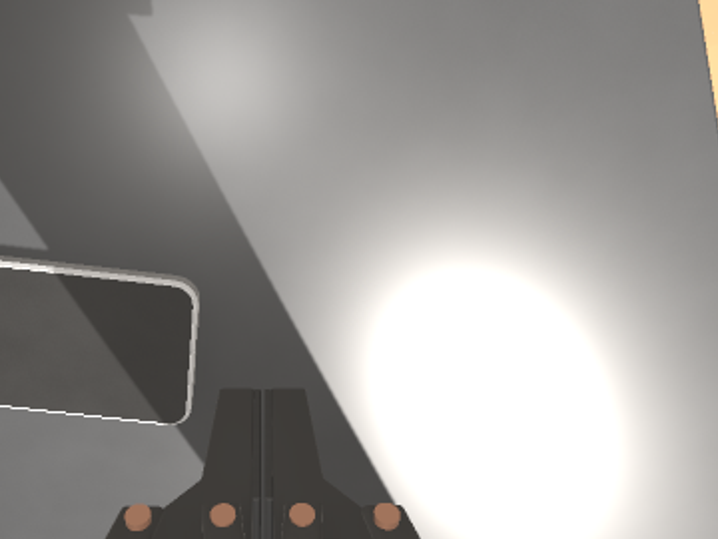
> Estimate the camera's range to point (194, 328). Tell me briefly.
Close to 257mm.
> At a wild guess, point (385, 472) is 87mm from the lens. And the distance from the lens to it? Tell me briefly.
310mm.
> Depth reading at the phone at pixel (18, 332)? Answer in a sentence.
The depth is 247mm.
